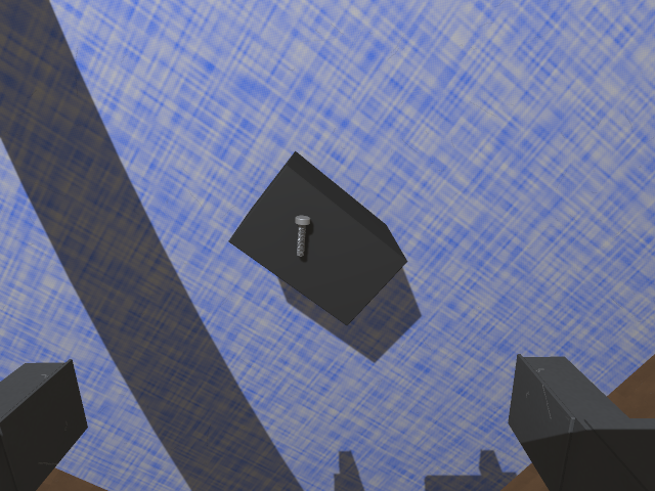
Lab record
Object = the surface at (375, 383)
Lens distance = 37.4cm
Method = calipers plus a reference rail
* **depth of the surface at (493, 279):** 34cm
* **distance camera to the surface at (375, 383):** 37.4cm
